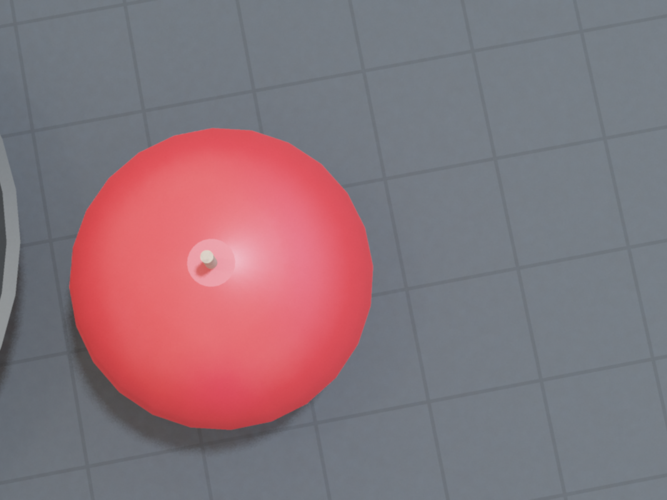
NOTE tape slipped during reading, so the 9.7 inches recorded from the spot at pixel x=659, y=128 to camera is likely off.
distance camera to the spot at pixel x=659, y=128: 12.9 inches.
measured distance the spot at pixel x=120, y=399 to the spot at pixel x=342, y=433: 2.2 inches.
